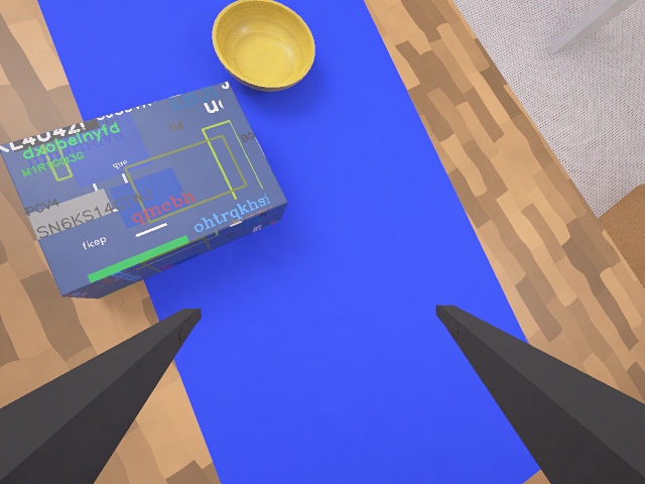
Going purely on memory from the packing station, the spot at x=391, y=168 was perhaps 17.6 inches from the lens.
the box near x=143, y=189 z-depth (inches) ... 8.4
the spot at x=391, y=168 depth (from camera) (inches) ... 12.6
